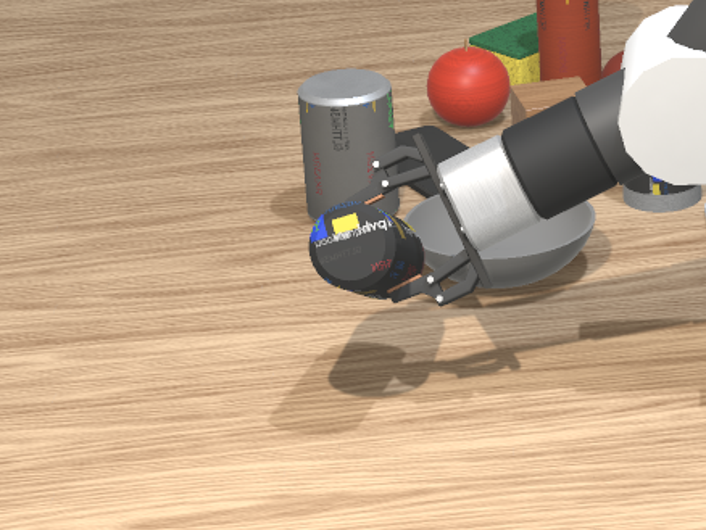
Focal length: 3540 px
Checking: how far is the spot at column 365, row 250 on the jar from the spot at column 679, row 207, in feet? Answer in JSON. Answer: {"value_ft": 1.5}
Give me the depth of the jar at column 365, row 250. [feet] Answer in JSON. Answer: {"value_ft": 7.9}
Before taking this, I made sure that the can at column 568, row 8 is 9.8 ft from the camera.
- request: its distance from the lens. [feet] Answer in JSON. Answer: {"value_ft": 9.8}
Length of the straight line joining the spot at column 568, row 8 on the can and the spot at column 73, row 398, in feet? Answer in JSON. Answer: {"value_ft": 2.1}
